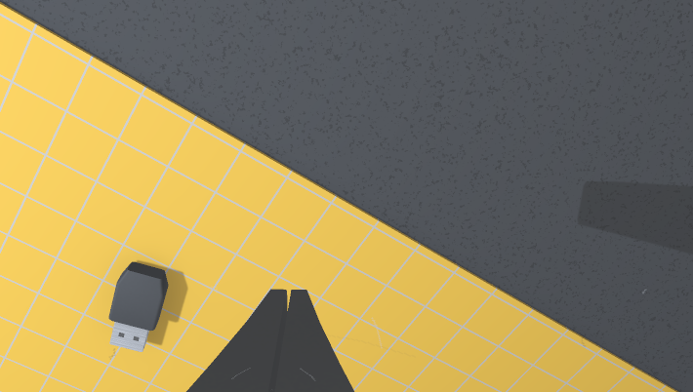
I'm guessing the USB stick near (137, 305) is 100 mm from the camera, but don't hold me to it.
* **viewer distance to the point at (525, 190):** 201 mm.
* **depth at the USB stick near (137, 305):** 205 mm.
